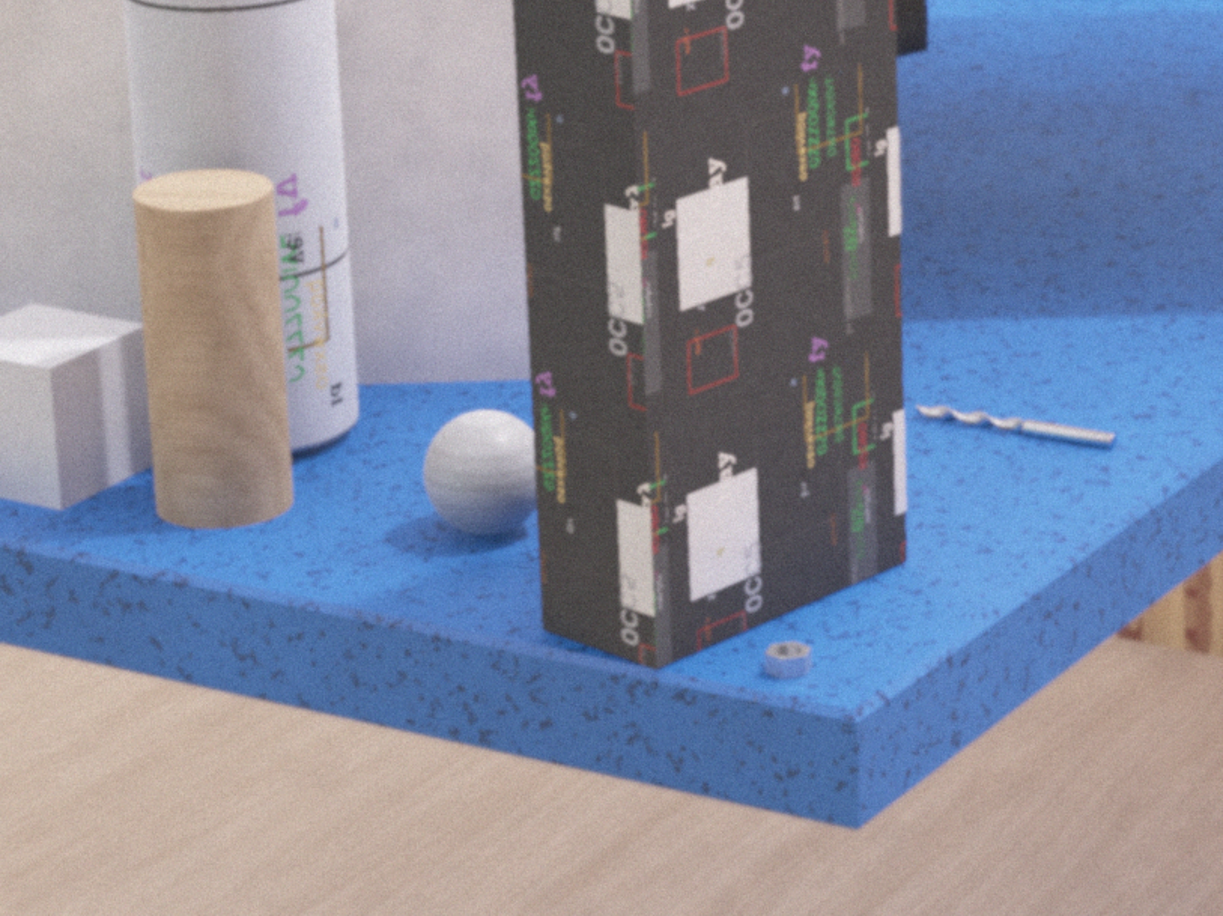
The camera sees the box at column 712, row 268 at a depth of 1.075 metres.
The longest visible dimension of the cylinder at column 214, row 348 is 0.09 metres.
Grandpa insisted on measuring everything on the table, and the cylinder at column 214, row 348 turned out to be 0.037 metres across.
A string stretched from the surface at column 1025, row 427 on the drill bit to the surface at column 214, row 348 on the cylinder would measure 0.235 metres.
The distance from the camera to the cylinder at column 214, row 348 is 1.279 metres.
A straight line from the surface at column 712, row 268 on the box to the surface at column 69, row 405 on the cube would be 0.228 metres long.
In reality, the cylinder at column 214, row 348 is 0.037 metres wide.
